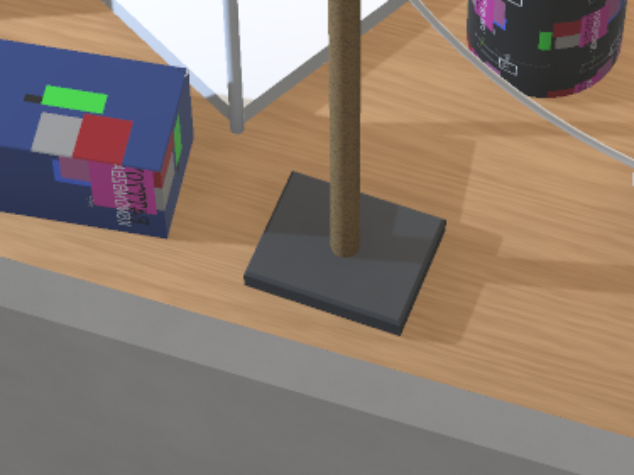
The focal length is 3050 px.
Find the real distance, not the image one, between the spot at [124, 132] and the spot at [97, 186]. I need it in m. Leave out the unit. 0.04
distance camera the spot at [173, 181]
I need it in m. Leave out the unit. 1.67
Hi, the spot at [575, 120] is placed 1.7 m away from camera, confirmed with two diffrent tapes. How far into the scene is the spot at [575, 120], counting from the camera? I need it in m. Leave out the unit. 1.7
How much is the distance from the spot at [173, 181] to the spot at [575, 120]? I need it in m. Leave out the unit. 0.23
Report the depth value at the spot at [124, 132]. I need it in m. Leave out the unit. 1.62
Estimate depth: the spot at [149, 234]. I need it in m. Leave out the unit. 1.66
